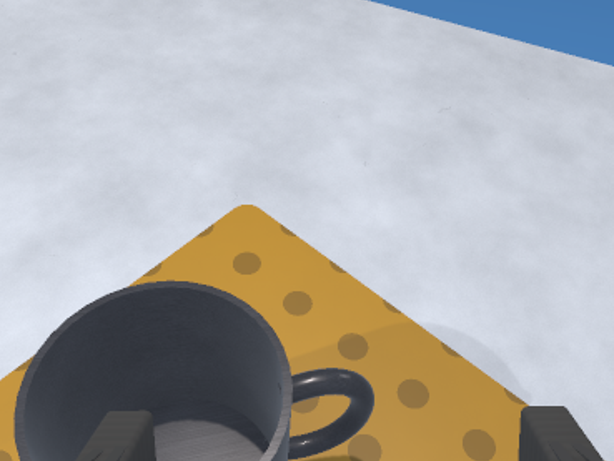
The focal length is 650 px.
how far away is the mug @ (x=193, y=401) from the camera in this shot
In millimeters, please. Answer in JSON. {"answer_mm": 322}
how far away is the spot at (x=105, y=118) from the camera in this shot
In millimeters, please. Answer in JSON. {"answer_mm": 456}
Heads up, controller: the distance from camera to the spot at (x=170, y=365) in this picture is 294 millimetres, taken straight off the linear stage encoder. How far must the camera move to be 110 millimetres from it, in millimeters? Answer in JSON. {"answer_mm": 184}
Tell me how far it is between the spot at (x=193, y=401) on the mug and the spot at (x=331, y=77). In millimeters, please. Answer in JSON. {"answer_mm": 278}
